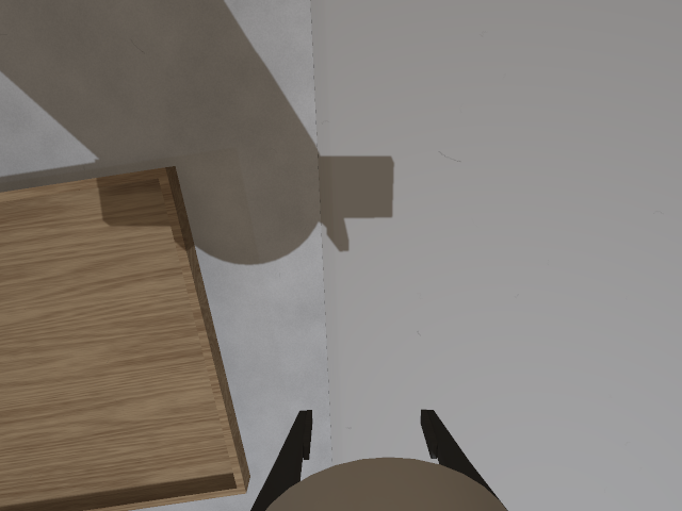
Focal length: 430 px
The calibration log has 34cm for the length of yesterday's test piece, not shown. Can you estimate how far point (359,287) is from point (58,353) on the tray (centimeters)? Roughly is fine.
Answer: 16cm
